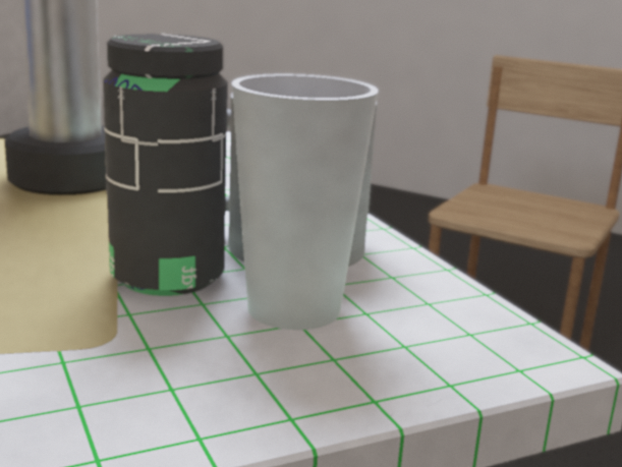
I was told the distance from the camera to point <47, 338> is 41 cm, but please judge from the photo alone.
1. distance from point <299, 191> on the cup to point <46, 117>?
28 cm
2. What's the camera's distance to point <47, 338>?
36.7 cm
